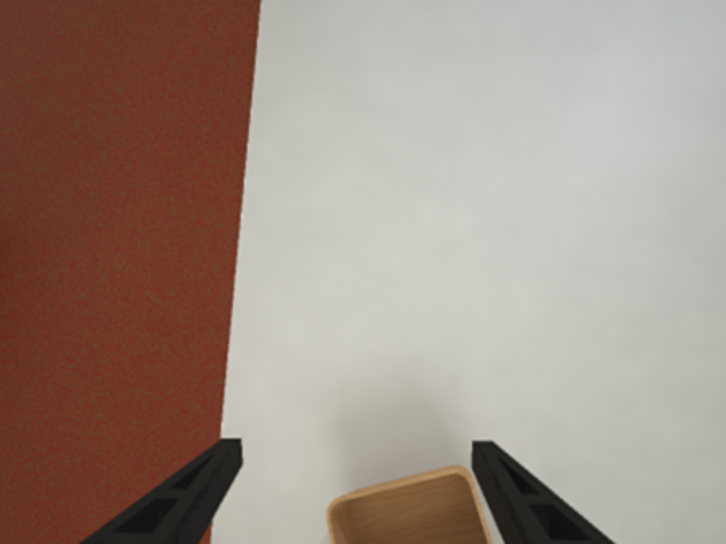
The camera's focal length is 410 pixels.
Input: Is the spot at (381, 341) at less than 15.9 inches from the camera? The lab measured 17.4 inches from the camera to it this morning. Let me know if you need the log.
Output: Nope.
